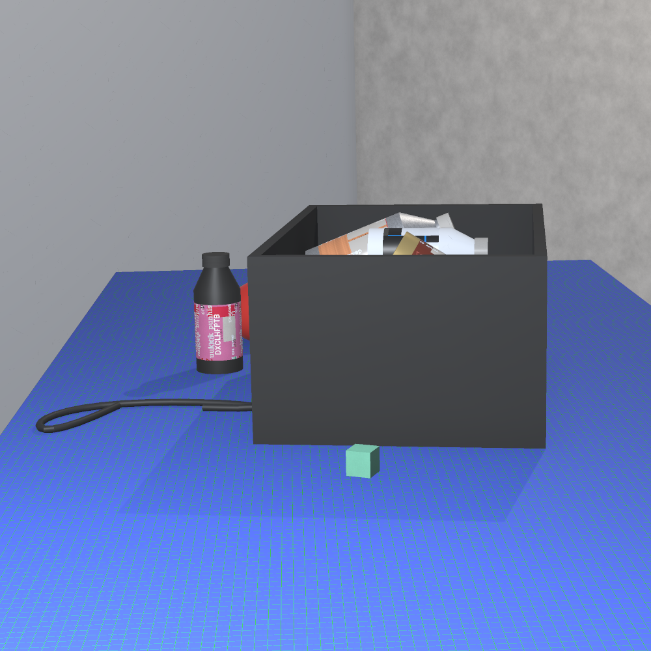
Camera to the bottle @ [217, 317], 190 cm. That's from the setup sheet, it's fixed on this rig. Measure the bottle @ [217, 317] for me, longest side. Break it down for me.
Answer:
Distance from the camera ≈ 190.0 cm (from the question)
Edge pixels: (215, 252), (220, 373)
Apparent size = √((220 - 215)² + (373 - 252)²) = 121 px
Focal length ≈ 1470 px
Actual size = distance from the camera · apparent size / focal length = 190.0 · 121 / 1470 = 15.6 cm
